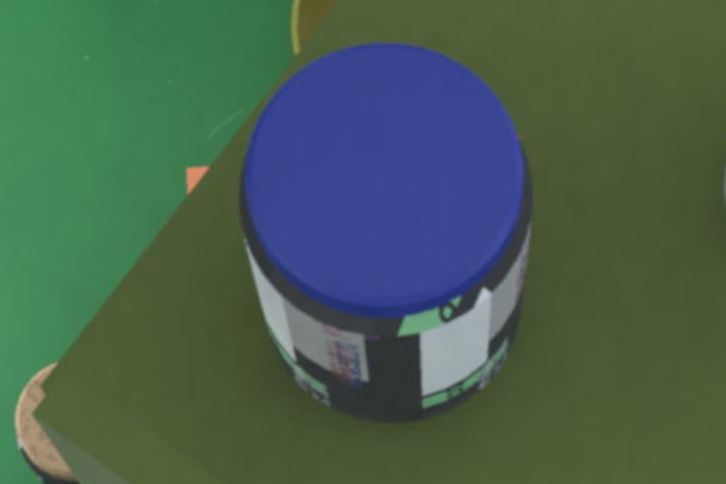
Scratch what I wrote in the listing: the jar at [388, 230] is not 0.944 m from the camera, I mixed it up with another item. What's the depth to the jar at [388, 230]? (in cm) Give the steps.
True size ≈ 7.9 cm
Opposite edges: (244, 233), (529, 233)
Size in the image = 529 − 244 = 285 px
Focal length ≈ 2420 px
Distance = focal length × true size ÷ size in the image = 2420 × 7.9 ÷ 285 = 67.1 cm
